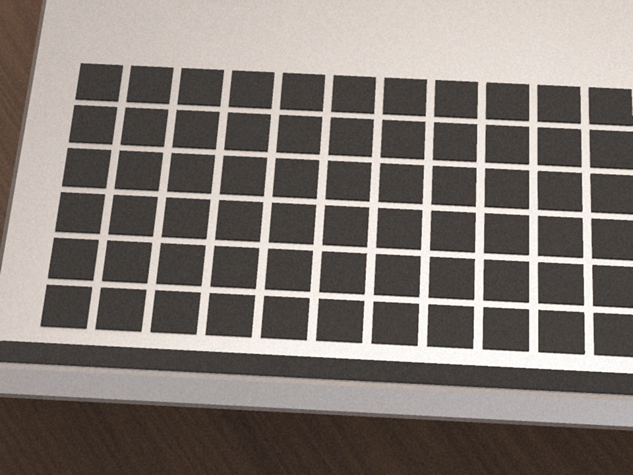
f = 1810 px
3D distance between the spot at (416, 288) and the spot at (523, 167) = 64 mm
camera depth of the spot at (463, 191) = 649 mm
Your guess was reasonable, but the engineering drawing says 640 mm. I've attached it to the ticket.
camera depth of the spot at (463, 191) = 640 mm
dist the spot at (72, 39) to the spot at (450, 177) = 152 mm
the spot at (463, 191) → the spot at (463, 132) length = 25 mm
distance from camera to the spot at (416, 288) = 620 mm
